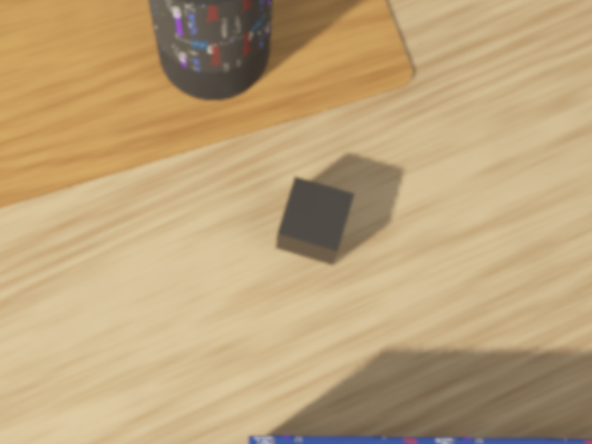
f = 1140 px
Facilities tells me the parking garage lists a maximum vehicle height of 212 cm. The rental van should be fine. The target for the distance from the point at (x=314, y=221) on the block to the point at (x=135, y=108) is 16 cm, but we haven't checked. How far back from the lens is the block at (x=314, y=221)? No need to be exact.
Roughly 55 cm.
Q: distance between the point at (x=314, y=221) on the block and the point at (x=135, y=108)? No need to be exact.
I get 12 cm.
